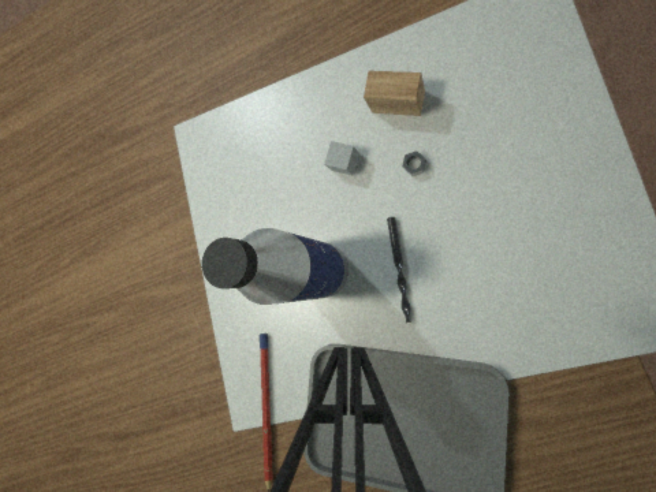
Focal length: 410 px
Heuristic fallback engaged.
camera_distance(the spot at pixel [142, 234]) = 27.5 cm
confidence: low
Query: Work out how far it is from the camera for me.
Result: I'd say 47.5 cm.
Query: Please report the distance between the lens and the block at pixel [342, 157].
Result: It's 37.7 cm away.
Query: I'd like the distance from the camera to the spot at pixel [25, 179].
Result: Its depth is about 54.3 cm.
